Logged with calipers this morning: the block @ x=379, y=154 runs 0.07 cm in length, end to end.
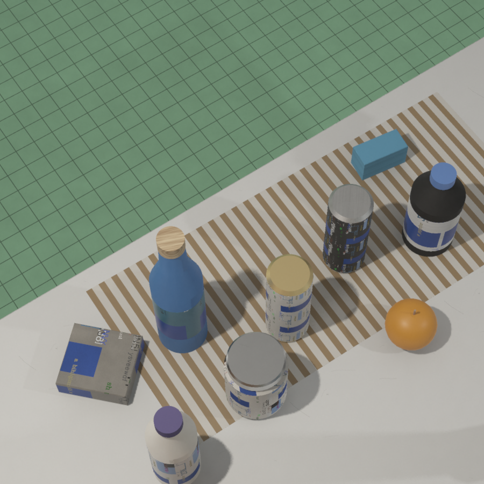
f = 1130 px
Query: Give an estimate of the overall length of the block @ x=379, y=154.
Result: Roughly 0.07 metres. The 0.07 cm figure must have the wrong number or unit.
